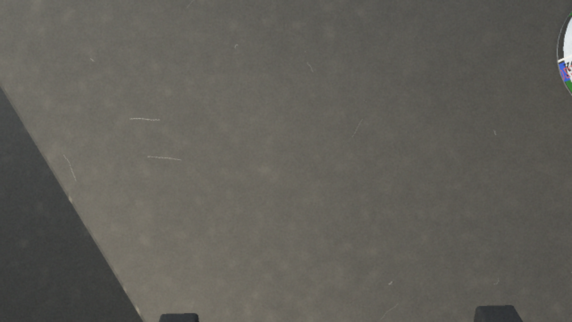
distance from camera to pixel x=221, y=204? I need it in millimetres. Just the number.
243

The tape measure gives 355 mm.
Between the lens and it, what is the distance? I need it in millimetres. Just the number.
355

